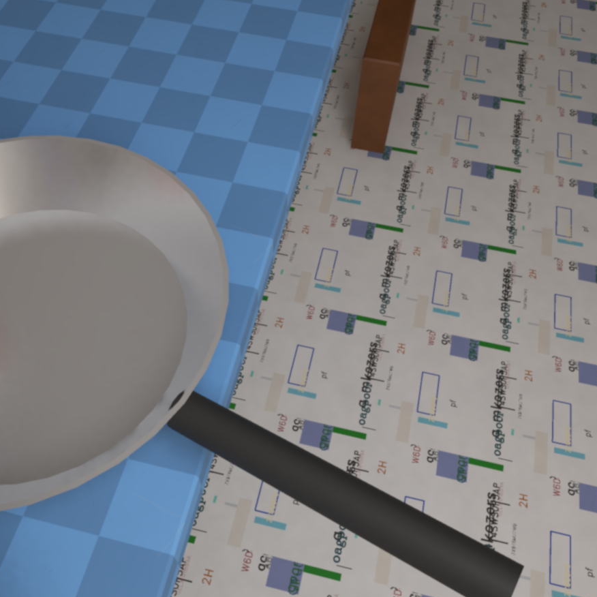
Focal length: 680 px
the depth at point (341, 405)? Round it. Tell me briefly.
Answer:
Point (341, 405) sits 51 inches from the camera.
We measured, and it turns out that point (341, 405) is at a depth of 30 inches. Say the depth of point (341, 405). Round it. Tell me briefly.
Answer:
The camera is separated from point (341, 405) by 30 inches.
